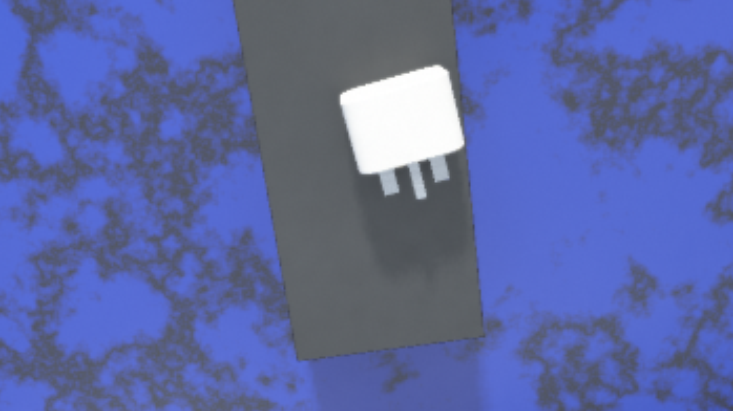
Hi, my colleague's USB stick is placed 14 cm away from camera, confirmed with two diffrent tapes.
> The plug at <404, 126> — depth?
32 cm from the camera.
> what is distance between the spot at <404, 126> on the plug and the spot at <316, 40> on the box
~6 cm
